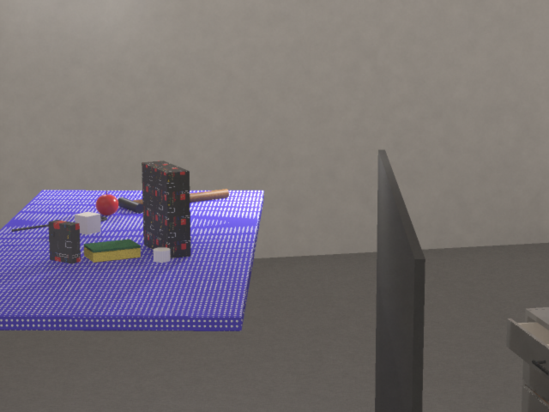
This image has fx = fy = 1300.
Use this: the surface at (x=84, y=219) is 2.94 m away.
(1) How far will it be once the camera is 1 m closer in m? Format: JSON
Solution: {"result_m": 1.94}
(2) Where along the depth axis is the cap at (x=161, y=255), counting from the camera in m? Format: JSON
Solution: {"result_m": 2.68}
